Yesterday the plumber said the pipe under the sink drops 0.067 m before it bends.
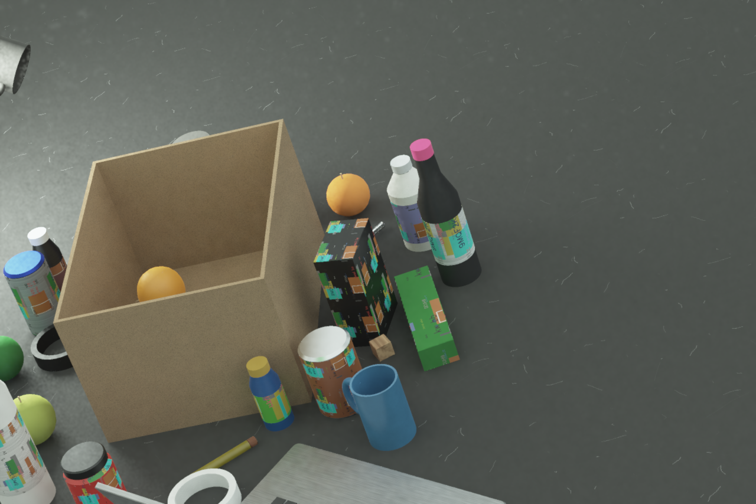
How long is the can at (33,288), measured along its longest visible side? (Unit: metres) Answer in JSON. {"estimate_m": 0.12}
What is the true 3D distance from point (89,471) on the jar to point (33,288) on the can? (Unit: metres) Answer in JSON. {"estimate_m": 0.49}
